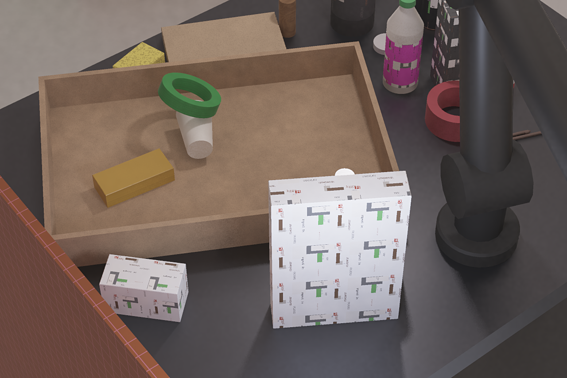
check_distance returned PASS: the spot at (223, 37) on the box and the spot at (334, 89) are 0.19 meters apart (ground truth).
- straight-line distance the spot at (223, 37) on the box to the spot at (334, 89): 0.19 meters.
